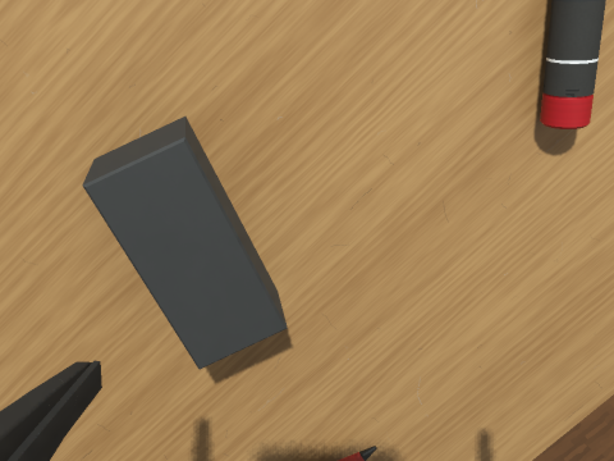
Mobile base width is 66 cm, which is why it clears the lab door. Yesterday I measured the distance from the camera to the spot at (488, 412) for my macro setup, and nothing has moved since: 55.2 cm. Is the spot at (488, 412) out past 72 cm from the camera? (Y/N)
N
